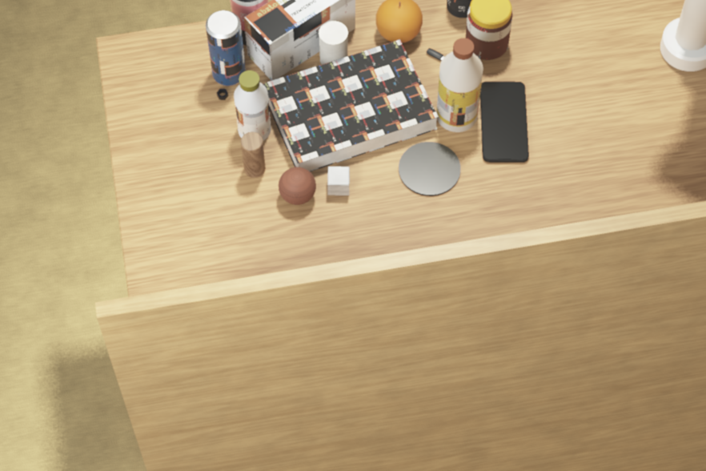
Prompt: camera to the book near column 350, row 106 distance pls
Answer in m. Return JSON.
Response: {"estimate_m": 2.38}

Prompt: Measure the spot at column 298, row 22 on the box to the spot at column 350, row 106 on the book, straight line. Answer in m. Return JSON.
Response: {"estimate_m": 0.15}

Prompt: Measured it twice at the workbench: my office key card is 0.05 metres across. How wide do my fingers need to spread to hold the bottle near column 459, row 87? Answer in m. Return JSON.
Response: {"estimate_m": 0.06}

